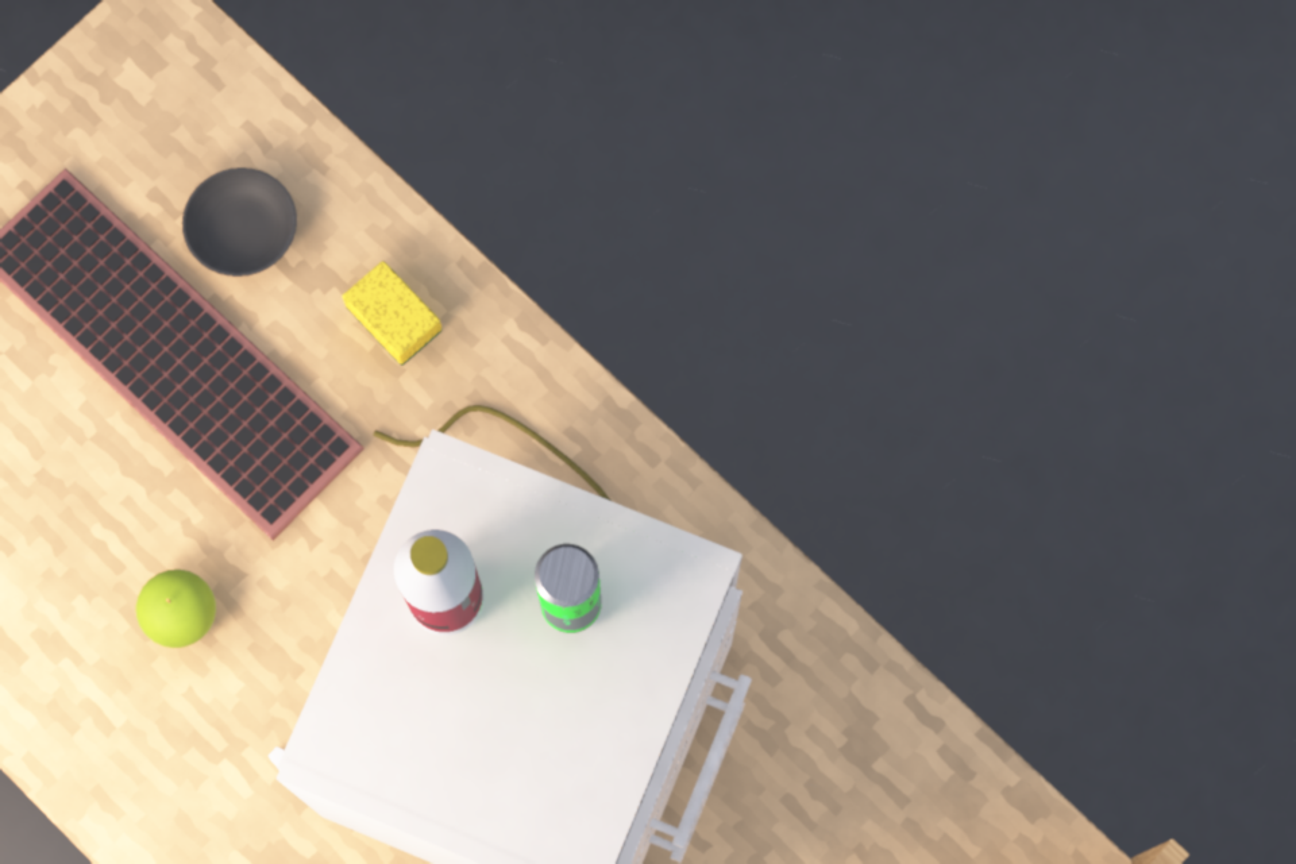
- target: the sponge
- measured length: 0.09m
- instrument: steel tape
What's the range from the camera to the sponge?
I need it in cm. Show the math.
Physical size = 9.0 cm (from the question)
Edges: (361, 279), (424, 346)
Apparent size = sqrt((424 - 361)^2 + (346 - 279)^2) = 92 px
Focal length ≈ 2560 px
Depth = focal length * physical size / apparent size = 2560 * 9.0 / 92 = 250.4 cm
